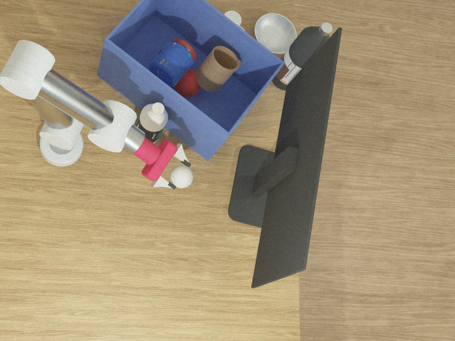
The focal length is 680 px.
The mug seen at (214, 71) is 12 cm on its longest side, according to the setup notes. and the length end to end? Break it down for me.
Actual size = 12.0 cm (your figure)
No estimate is needed, so the answer is 12.0 cm.
